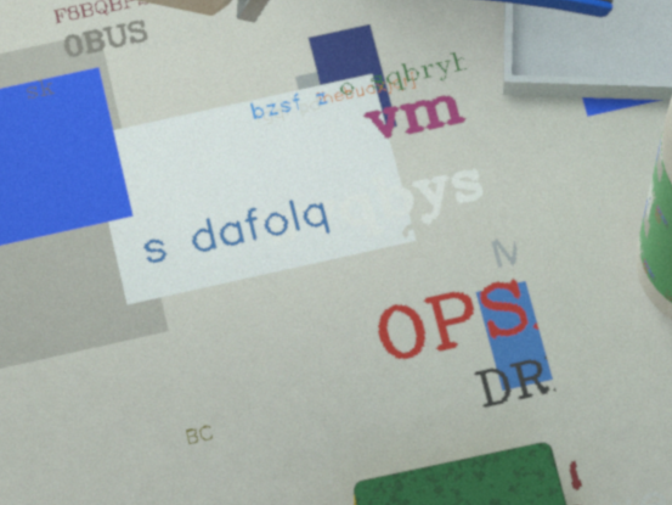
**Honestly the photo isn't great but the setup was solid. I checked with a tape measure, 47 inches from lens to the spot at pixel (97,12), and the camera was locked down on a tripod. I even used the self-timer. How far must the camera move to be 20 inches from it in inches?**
That comes to 27 inches.

